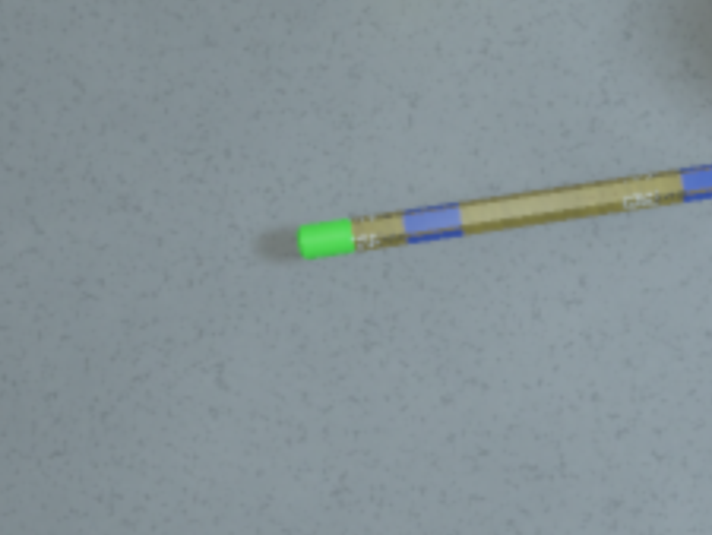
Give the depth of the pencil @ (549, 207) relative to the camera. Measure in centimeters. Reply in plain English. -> In camera coordinates, the pencil @ (549, 207) has a depth of 27.6 cm.
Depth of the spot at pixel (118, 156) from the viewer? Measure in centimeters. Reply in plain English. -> The distance from the camera to the spot at pixel (118, 156) is 29.9 cm.
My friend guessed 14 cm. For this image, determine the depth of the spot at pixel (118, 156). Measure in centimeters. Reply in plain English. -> Seen from the camera, the spot at pixel (118, 156) lies at a depth of 29.9 cm.
